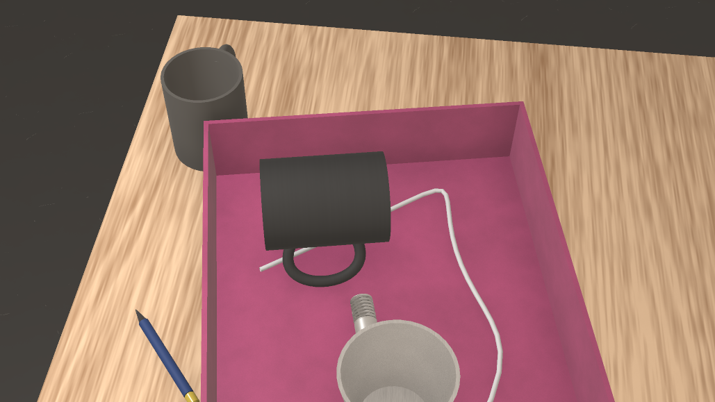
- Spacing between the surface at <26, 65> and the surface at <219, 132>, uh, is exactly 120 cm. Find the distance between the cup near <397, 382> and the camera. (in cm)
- About 76.8 cm
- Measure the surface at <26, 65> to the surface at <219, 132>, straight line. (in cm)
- 120 cm
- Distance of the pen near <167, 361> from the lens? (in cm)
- About 78.2 cm
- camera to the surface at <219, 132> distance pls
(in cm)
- About 87.6 cm
